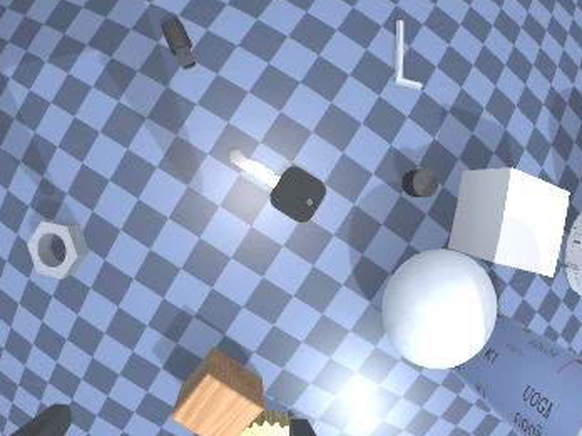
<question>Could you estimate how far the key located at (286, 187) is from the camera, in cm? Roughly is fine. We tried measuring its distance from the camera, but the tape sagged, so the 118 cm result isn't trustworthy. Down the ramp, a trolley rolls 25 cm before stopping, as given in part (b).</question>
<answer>about 21 cm</answer>
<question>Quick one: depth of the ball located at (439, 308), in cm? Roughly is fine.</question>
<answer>about 16 cm</answer>
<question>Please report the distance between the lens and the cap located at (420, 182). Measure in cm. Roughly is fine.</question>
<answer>about 20 cm</answer>
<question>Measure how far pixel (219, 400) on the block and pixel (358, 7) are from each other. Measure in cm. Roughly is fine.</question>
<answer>about 25 cm</answer>
